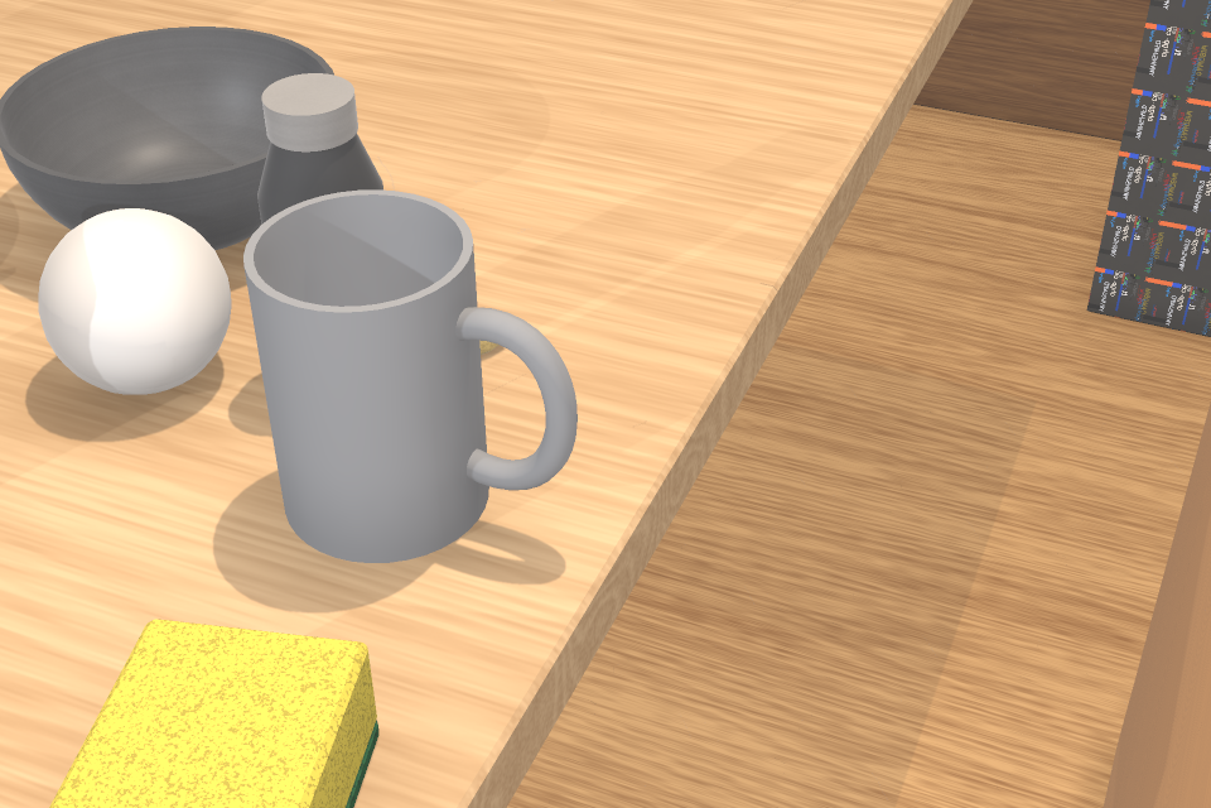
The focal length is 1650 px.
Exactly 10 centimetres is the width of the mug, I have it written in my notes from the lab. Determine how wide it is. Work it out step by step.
True span ≈ 10.0 cm (given)
No estimate is needed, so the answer is 10.0 cm.
